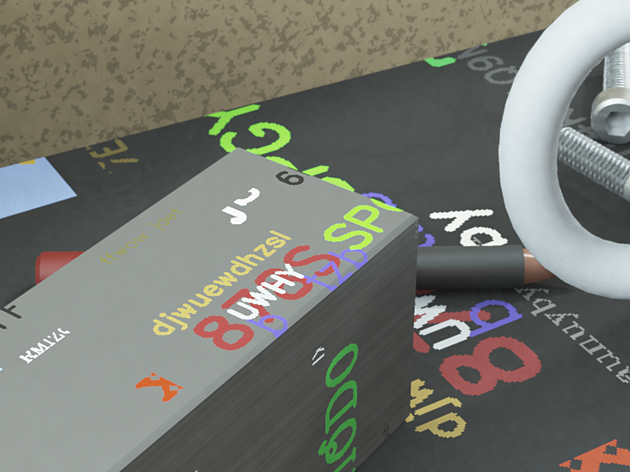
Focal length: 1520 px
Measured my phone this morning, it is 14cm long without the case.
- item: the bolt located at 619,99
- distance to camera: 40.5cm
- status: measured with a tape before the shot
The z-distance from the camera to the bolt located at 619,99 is 40.5cm.
